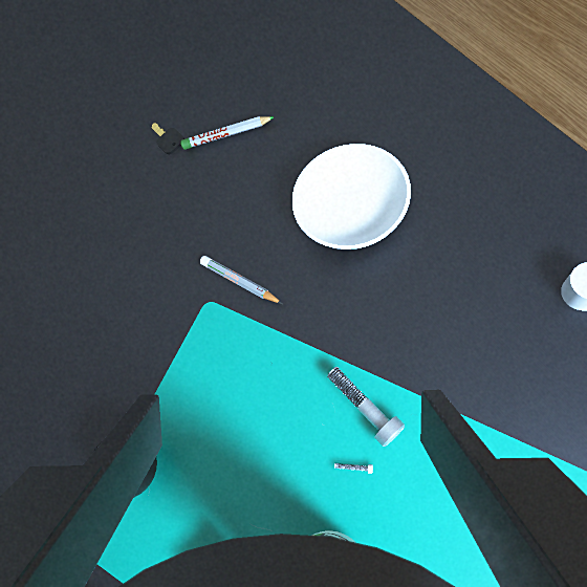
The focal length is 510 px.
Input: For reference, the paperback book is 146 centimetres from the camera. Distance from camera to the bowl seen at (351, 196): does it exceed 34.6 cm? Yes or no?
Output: Yes
